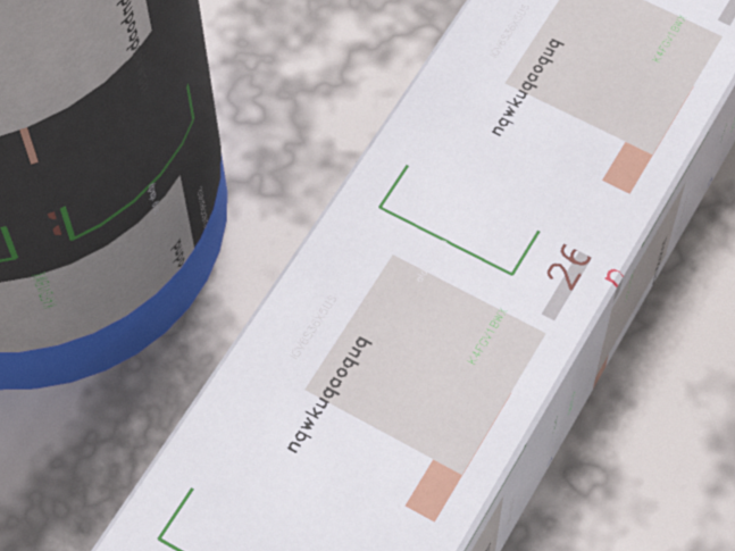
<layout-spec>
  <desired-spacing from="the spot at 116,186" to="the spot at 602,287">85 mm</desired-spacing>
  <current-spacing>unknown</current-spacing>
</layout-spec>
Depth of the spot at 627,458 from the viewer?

Roughly 308 mm

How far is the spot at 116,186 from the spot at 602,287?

Roughly 72 mm

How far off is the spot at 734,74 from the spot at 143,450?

Roughly 112 mm

